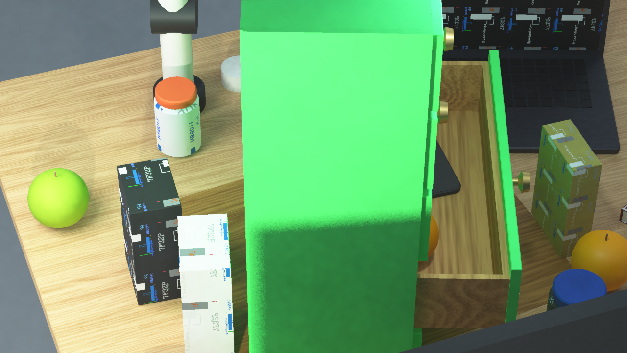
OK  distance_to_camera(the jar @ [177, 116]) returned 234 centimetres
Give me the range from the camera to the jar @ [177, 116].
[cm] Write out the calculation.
Distance ≈ 234.0 cm (as stated)
No estimate is needed, so the answer is 234.0 cm.
